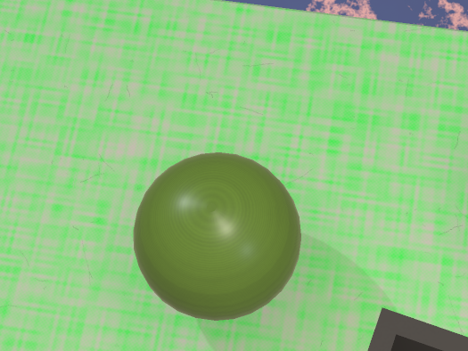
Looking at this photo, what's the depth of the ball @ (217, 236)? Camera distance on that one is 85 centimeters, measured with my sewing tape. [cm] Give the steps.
Distance from the camera = 85.0 cm (from the question)
No estimate is needed, so the answer is 85.0 cm.
